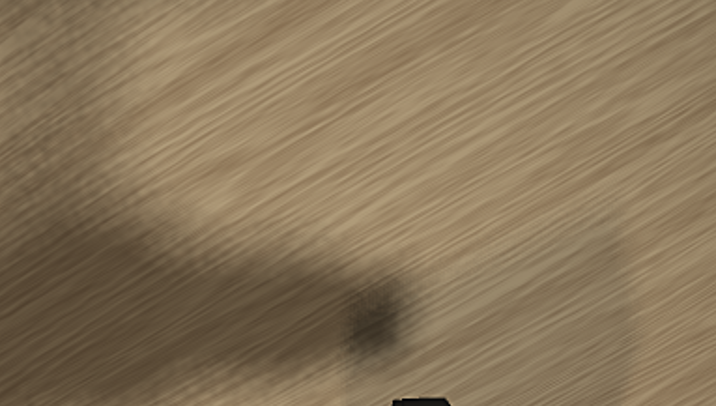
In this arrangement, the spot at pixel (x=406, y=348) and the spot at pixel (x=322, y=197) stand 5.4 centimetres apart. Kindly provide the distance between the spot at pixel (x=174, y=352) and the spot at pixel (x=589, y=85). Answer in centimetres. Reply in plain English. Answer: Straight-line distance, the spot at pixel (x=174, y=352) to the spot at pixel (x=589, y=85): 13.8 centimeters.
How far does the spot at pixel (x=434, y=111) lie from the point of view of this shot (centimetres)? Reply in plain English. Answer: The z-distance from the camera to the spot at pixel (x=434, y=111) is 20.7 centimeters.
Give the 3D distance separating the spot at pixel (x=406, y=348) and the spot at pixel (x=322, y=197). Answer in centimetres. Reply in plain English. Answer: The spot at pixel (x=406, y=348) and the spot at pixel (x=322, y=197) are 5.4 centimeters apart.
